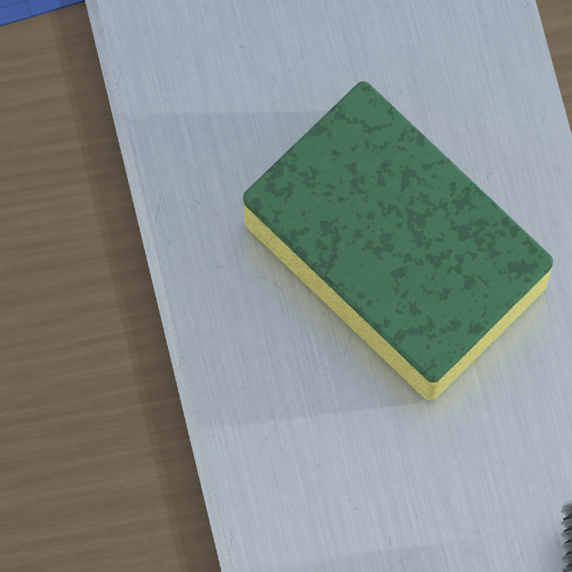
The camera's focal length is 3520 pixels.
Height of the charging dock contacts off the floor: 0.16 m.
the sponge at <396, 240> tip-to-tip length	0.1 m.
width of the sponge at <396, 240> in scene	0.07 m.
